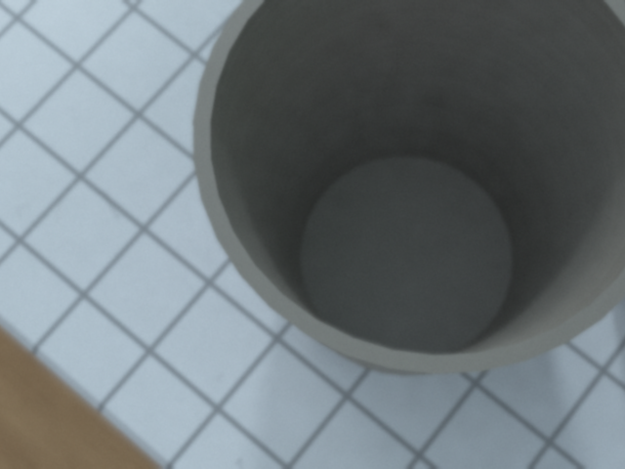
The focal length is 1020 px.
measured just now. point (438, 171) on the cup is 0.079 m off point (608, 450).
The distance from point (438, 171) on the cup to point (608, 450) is 0.079 m.
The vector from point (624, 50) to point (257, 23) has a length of 0.065 m.
